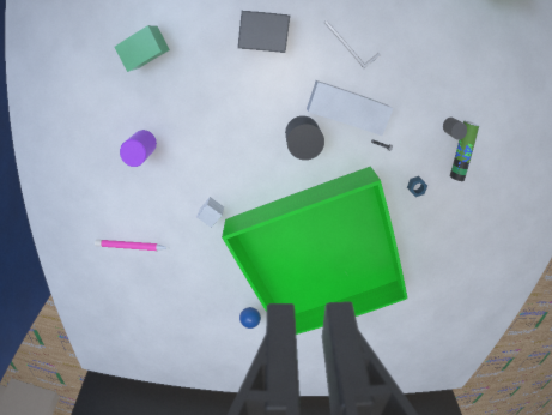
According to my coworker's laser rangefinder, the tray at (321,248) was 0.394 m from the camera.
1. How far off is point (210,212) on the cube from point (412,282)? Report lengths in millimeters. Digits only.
281
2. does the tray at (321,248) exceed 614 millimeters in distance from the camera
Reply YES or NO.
NO
